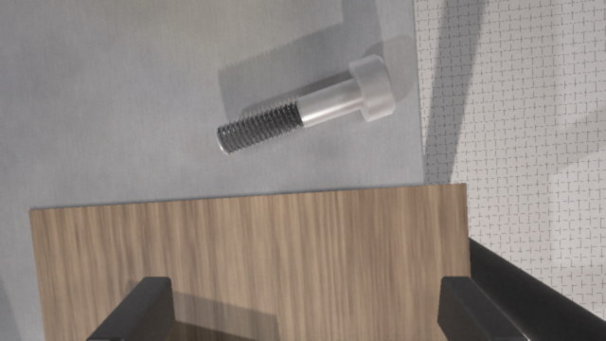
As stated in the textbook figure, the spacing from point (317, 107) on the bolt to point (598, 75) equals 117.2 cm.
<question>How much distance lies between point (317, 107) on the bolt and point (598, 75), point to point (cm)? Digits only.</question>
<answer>117.2</answer>
